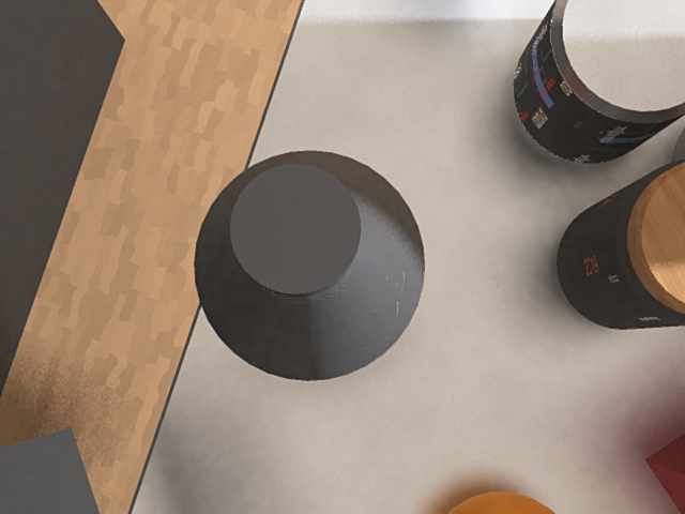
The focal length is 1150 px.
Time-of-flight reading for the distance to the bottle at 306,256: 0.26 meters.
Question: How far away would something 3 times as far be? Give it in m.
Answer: 0.78 m

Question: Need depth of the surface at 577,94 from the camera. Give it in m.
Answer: 0.459 m

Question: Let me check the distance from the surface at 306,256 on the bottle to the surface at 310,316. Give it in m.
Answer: 0.07 m

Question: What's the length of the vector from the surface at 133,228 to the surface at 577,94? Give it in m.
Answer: 0.931 m

